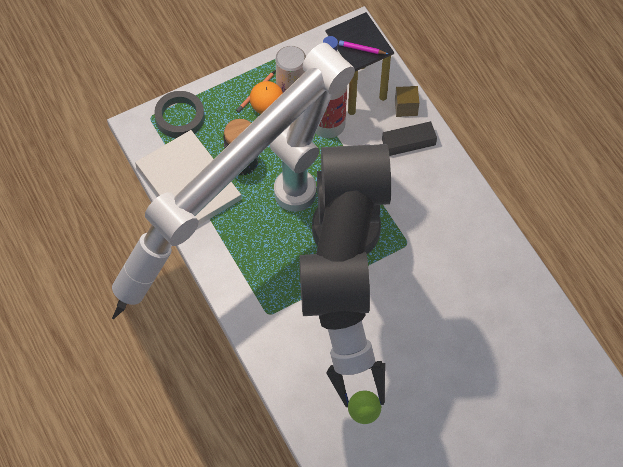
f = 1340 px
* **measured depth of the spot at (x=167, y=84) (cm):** 397
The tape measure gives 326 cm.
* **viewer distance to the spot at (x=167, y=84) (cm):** 326
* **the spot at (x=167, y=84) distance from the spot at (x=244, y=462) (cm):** 97
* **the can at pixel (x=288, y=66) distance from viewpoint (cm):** 235
